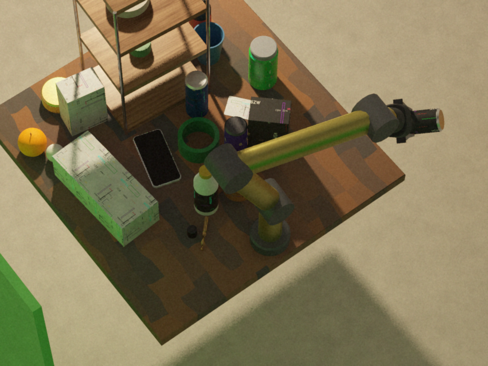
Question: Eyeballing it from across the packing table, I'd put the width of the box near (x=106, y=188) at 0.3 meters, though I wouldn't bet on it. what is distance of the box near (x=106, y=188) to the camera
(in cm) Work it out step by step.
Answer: Physical span ≈ 12.7 cm
Opposite edges: (86, 206), (125, 168)
Span in pixels = √((125 − 86)² + (206 − 168)²) = 54 px
Focal length ≈ 1700 px
Distance from the camera = focal length × physical span / span in pixels = 1700 × 12.7 / 54 = 399.8 cm
